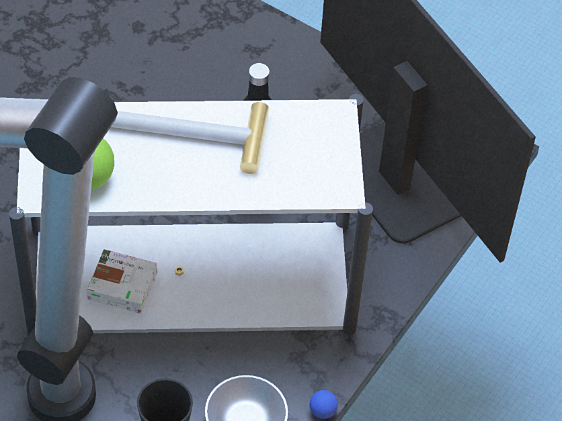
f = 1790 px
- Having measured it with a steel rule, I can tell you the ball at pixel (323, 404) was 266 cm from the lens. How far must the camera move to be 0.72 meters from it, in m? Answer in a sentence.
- That comes to 1.94 meters.
